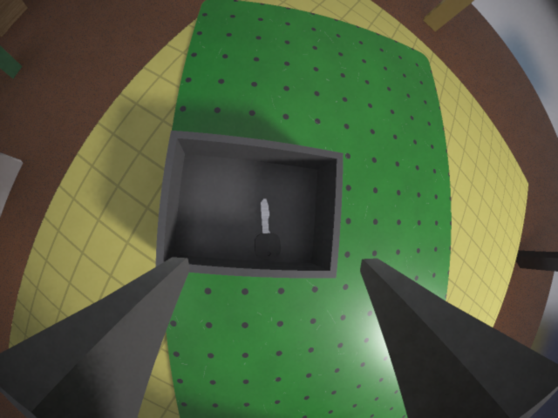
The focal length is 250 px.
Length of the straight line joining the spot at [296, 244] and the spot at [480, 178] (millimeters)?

322 mm

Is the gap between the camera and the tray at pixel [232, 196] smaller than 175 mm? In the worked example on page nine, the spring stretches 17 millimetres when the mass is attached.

No

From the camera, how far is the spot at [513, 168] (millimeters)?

334 mm

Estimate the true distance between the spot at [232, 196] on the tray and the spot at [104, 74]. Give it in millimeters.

1351 mm

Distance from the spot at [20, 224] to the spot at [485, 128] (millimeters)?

1812 mm

